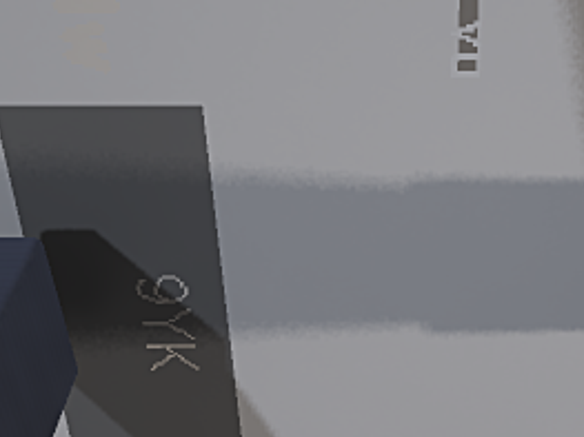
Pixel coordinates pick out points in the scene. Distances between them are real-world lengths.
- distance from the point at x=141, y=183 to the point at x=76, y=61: 0.014 m
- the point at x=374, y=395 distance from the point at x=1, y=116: 0.051 m
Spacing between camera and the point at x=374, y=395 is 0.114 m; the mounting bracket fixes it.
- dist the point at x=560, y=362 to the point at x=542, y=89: 0.033 m
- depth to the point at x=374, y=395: 0.114 m
